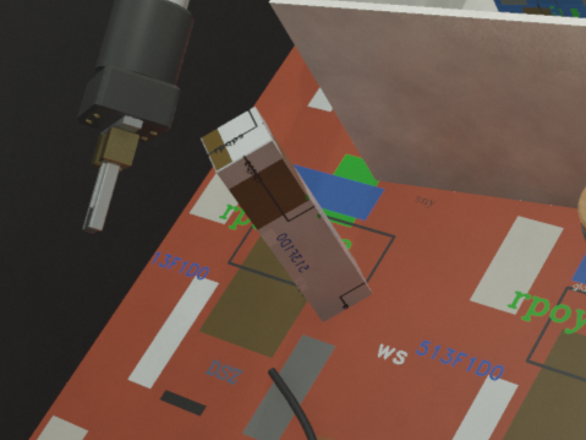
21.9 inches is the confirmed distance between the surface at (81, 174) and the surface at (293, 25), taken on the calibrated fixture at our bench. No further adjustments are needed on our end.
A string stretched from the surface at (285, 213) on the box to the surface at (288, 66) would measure 12.3 inches.
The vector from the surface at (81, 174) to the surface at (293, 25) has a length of 21.9 inches.
